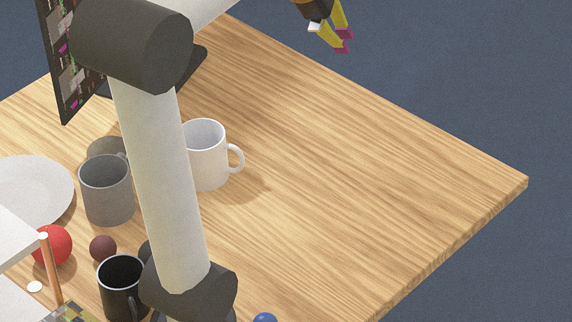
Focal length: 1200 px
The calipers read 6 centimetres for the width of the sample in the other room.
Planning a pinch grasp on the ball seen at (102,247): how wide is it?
5 centimetres
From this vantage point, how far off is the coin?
203 centimetres
